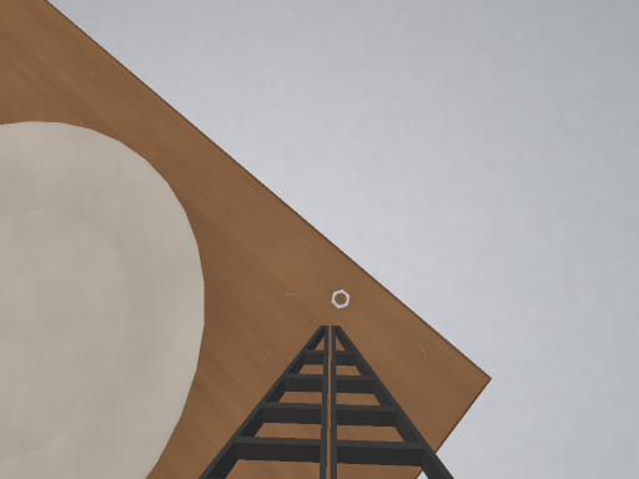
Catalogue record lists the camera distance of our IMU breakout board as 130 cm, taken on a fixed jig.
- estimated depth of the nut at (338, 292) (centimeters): 18.8
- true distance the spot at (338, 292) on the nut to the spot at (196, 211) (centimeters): 10.5
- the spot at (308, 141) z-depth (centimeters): 125.5
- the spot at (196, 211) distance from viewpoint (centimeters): 21.2
